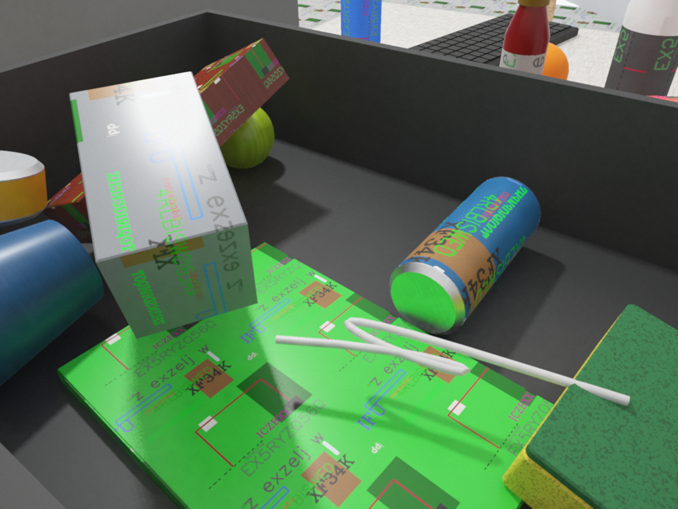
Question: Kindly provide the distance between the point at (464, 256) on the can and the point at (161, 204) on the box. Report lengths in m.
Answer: ~0.18 metres

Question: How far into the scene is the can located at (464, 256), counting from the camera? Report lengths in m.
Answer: ~0.332 metres

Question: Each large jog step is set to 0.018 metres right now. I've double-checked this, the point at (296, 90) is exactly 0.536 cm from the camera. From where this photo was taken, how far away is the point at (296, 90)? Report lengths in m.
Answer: That 0.536 cm doesn't fit this picture. I'd estimate 0.536 metres.

